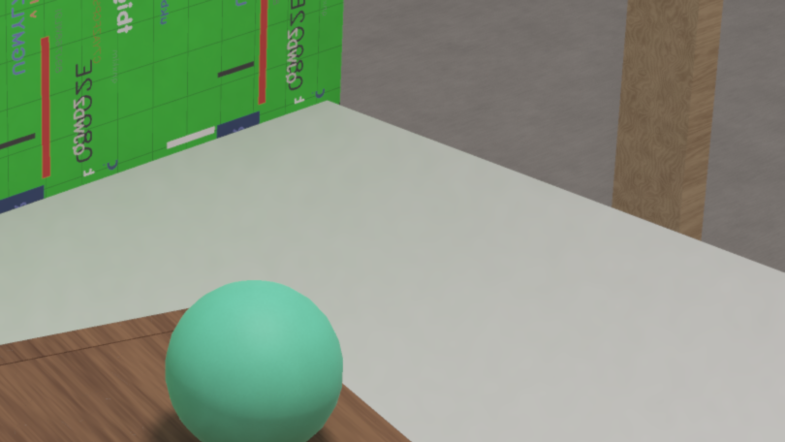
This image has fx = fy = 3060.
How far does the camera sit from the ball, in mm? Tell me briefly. It's roughly 1109 mm from the lens.
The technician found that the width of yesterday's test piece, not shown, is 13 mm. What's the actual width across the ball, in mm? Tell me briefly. Something like 66 mm.
